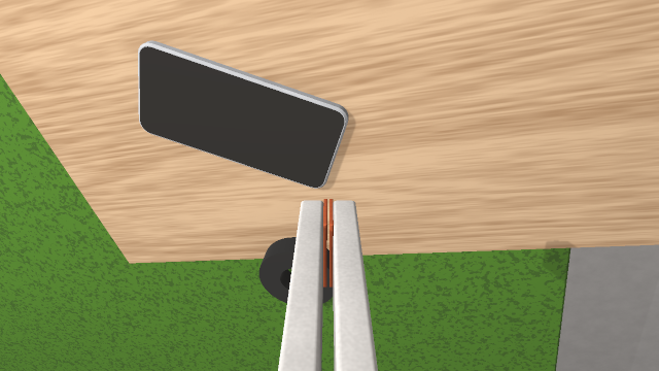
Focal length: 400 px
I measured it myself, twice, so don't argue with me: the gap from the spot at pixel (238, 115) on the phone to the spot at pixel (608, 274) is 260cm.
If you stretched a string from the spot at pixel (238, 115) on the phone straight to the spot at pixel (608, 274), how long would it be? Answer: 260cm.
